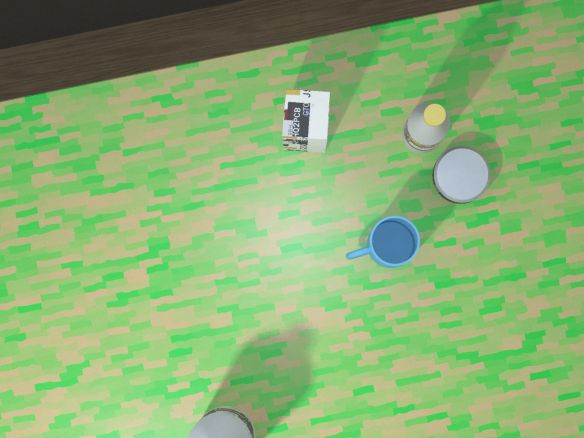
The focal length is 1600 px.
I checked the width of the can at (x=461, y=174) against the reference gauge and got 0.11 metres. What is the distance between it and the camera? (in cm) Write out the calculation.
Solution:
Real size ≈ 11.0 cm (your figure)
Endpoints: (440, 195), (481, 154)
Apparent size = sqrt((481 - 440)^2 + (195 - 154)^2) = 58 px
Depth = focal length * real size / apparent size = 1600 * 11.0 / 58 = 303.4 cm
